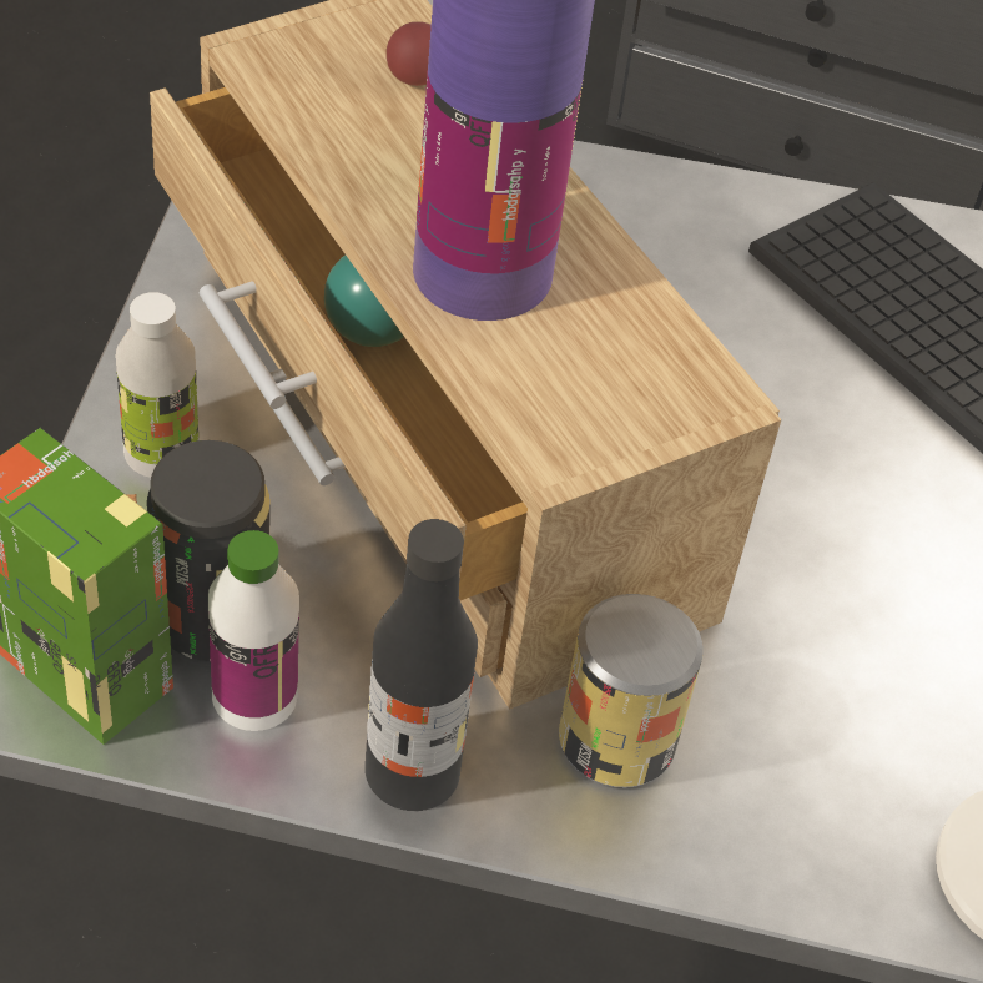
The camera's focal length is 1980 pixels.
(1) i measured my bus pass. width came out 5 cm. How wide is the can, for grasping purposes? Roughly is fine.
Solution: 7 cm
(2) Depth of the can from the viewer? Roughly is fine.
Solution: 116 cm
